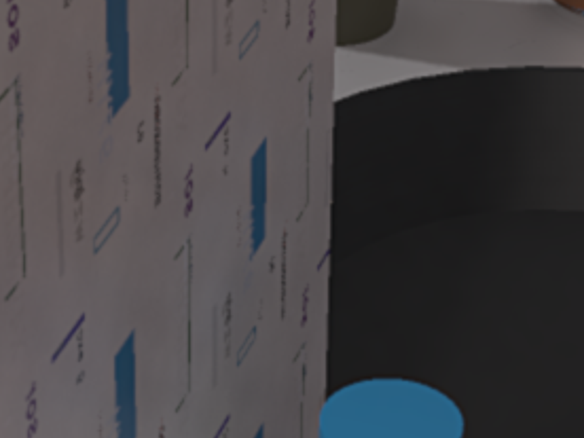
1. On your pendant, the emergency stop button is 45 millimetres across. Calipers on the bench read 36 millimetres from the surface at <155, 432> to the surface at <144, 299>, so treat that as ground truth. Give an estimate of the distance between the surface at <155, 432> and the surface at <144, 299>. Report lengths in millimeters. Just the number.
36
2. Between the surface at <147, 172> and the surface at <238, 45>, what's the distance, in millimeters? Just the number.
51
